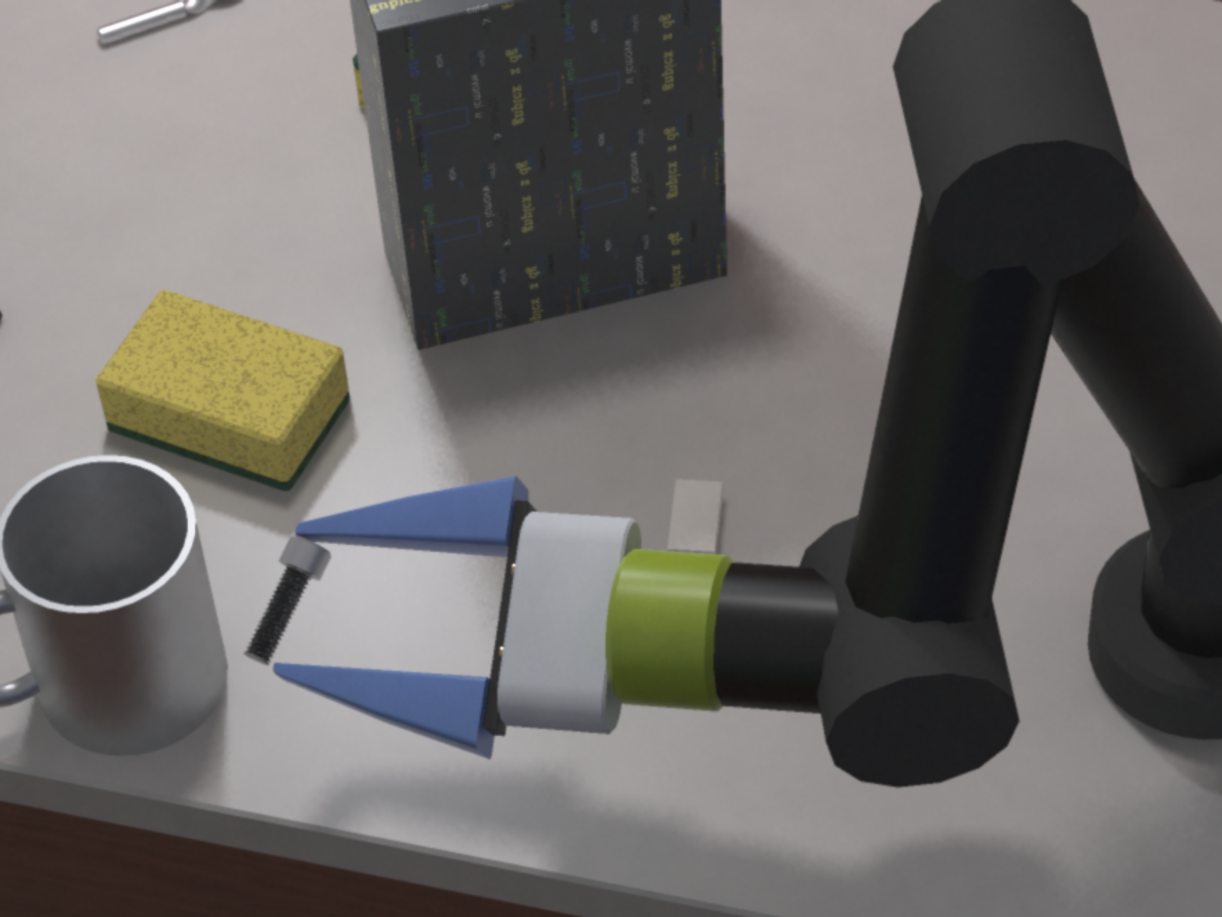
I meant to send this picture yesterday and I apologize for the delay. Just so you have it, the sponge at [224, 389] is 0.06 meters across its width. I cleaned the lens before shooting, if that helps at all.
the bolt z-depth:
1.15 meters
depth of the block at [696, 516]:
1.28 meters
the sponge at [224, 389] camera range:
1.29 meters
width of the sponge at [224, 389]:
0.06 meters
